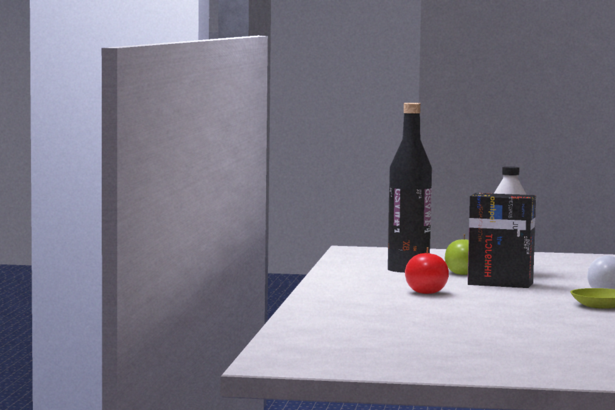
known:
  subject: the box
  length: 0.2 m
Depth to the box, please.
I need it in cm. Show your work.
True size = 20.0 cm (from the question)
Edges: (500, 286), (503, 194)
Apparent size = √((503 - 500)² + (286 - 194)²) = 92 px
Focal length ≈ 1730 px
Depth = focal length × true size / apparent size = 1730 × 20.0 / 92 = 376.1 cm
